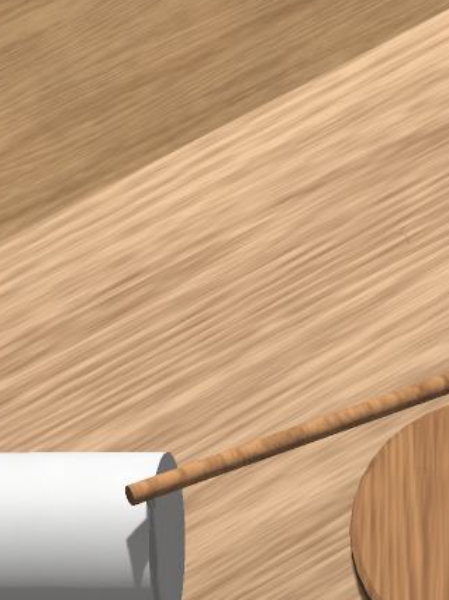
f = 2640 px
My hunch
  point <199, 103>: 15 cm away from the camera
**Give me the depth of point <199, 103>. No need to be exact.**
221 cm.

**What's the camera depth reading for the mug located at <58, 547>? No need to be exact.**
100 cm.

